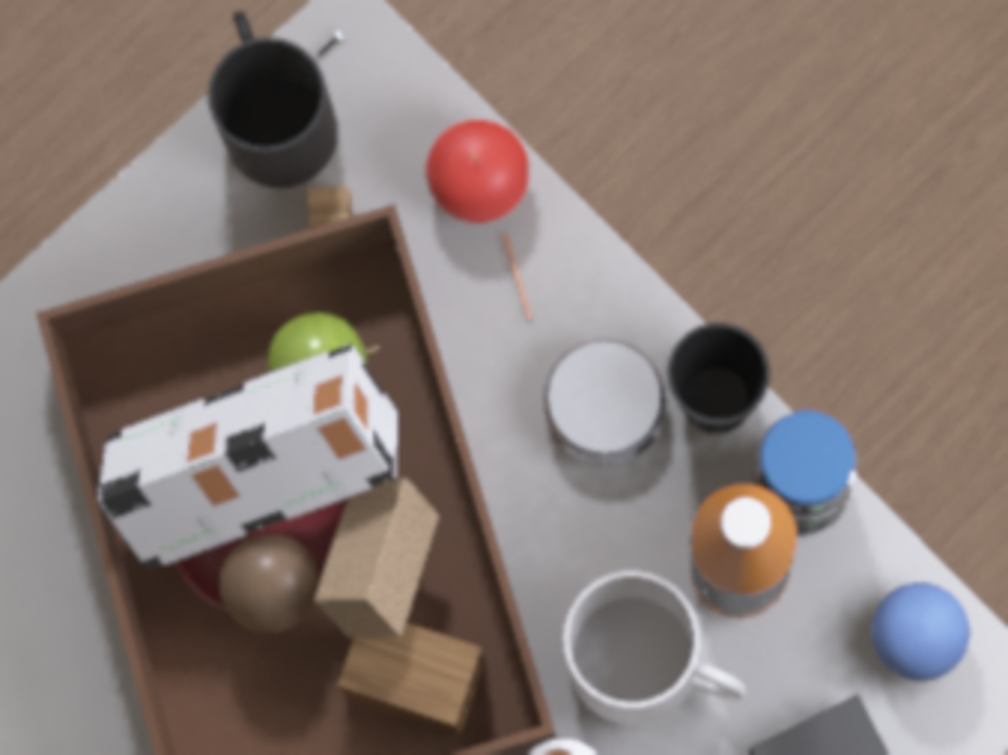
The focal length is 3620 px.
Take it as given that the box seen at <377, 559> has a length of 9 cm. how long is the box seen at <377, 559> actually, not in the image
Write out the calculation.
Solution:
True span = 9.0 cm (from the question)
There's nothing to calculate: the length is 9.0 cm.
